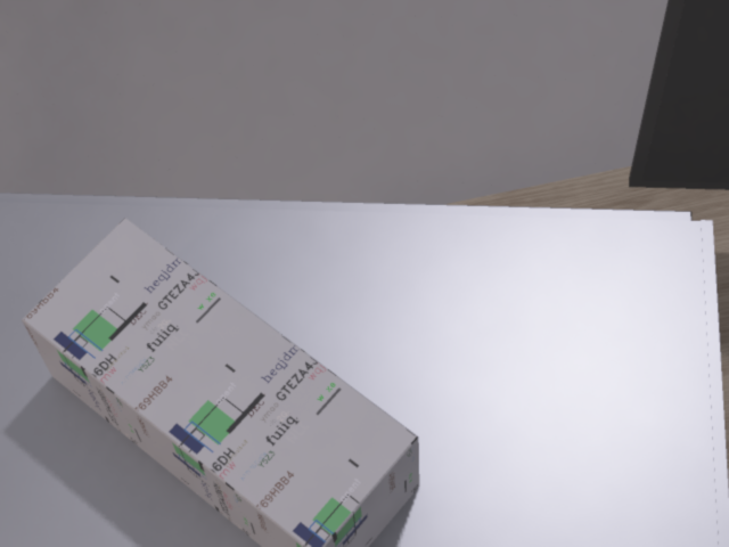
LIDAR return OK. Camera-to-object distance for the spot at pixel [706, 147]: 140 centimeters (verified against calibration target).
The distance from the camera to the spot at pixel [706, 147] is 140 centimeters.
